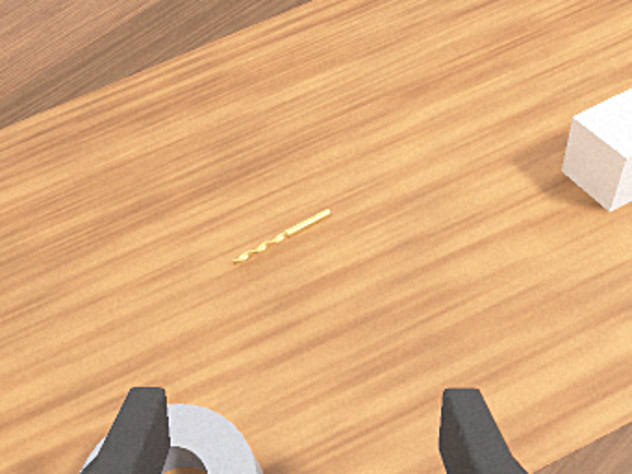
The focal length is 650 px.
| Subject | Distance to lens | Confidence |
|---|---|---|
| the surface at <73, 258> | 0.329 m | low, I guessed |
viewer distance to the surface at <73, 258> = 0.307 m
